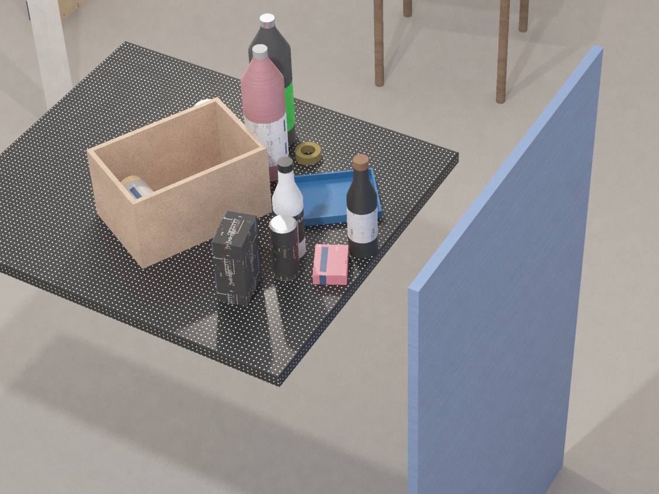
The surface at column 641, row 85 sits 5.1 m from the camera.
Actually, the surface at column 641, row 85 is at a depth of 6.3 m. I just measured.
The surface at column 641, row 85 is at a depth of 6.3 m.
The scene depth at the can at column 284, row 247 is 4 m.
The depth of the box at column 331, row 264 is 4 m.
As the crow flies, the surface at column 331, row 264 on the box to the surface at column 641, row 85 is 2.6 m.
